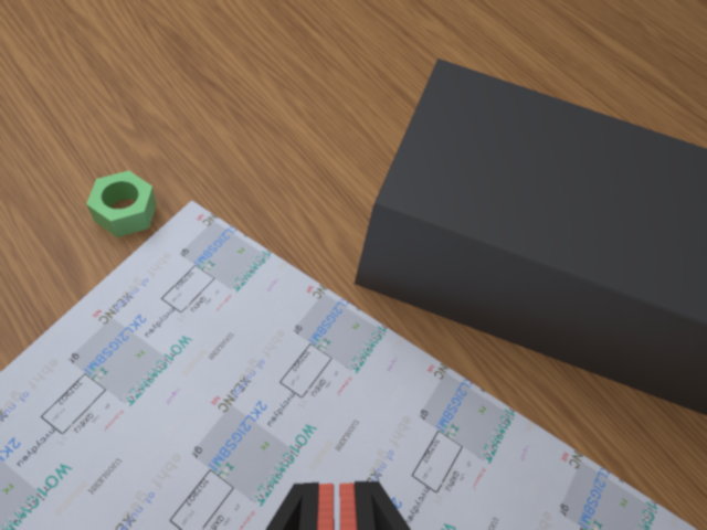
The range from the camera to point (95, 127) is 30.9 centimeters.
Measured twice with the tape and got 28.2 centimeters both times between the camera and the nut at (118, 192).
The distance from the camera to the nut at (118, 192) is 28.2 centimeters.
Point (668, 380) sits 25.1 centimeters from the camera.
